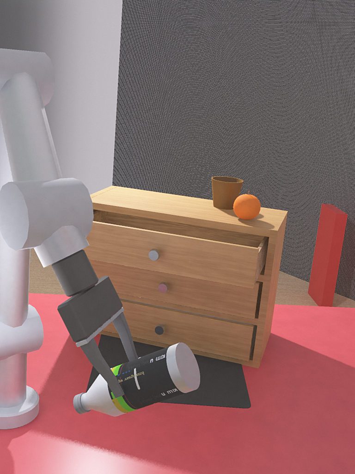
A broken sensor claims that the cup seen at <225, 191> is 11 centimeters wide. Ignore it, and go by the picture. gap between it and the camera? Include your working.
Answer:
Physical size ≈ 7.1 cm
Endpoints: (212, 193), (239, 193)
Size in pixels = 239 - 212 = 27 px
Focal length ≈ 590 px
Distance from the camera = focal length × physical size / size in pixels = 590 × 7.1 / 27 = 155.1 cm
